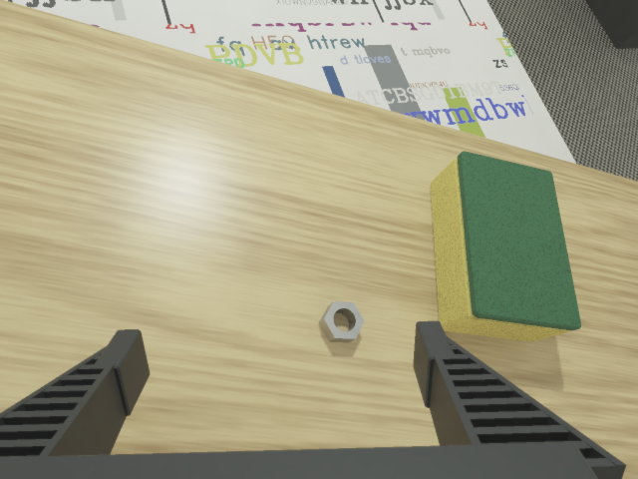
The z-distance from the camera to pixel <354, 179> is 0.288m.
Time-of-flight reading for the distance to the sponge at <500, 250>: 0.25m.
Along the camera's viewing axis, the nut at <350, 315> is 0.245m out.
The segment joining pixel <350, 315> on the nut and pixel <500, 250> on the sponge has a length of 0.089m.
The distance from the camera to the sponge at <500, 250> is 0.25m.
